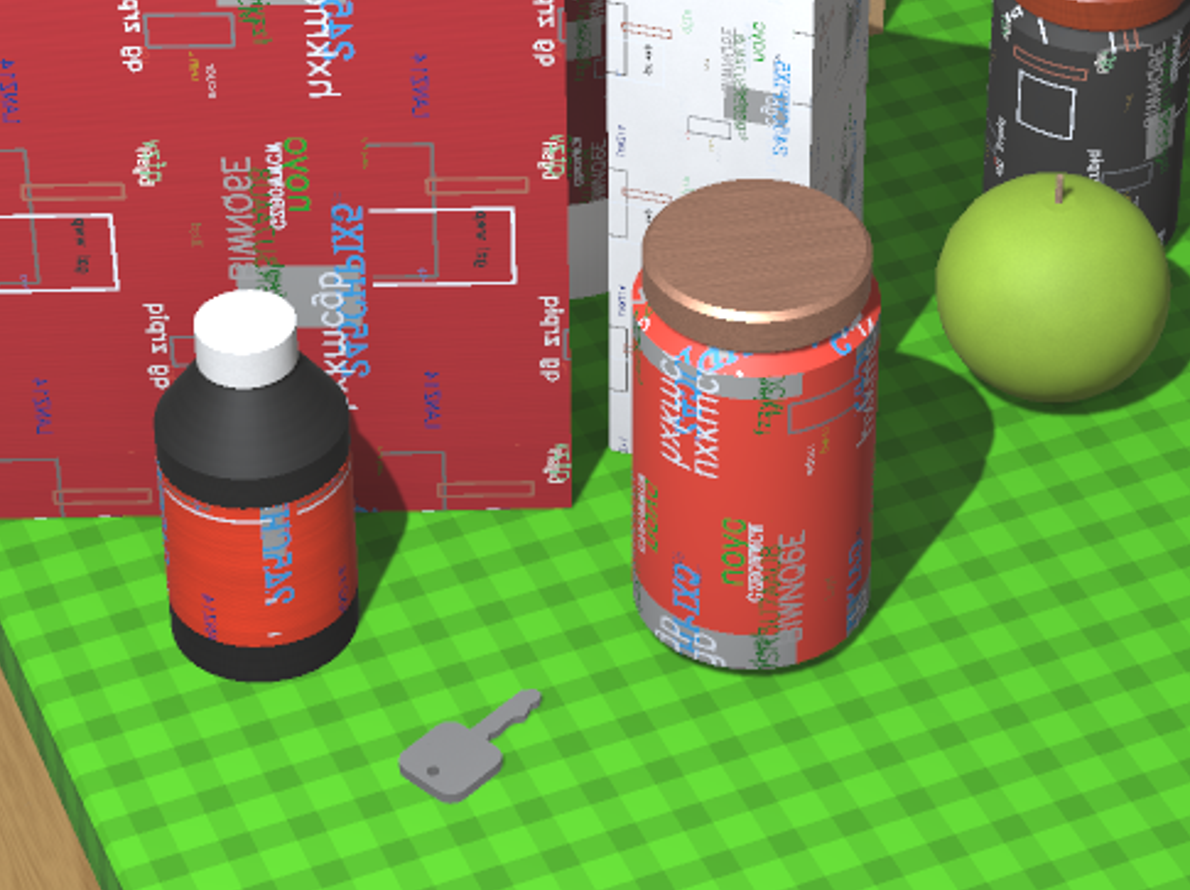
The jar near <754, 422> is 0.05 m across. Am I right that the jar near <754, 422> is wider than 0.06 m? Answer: No
